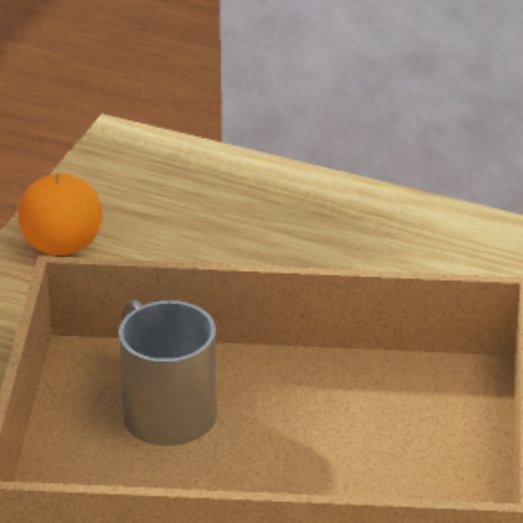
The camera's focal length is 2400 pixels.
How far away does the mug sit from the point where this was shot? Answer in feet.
5.7
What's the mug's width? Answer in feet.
0.2
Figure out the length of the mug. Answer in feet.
0.4
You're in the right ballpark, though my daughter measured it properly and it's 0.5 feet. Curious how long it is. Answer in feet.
0.5
